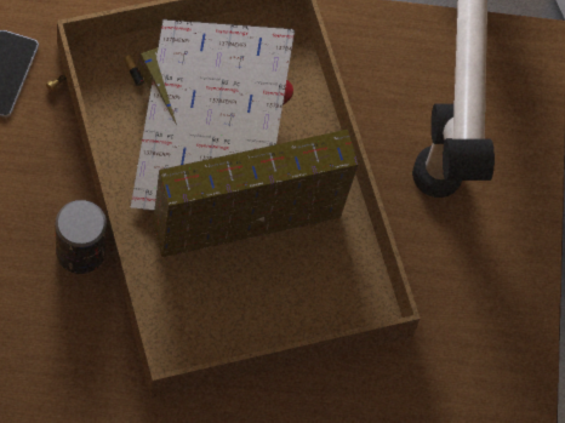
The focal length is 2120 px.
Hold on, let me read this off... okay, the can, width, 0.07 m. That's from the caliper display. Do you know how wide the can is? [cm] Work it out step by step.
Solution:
Actual span ≈ 7.0 cm (from the question)
Answer: 7.0 cm
